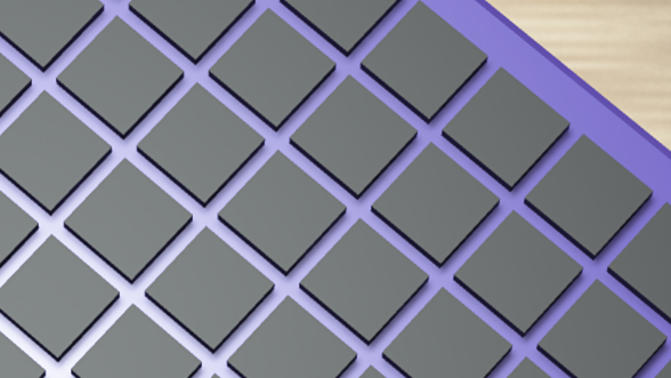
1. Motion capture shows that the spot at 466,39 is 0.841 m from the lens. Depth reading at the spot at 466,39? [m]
0.841 m.
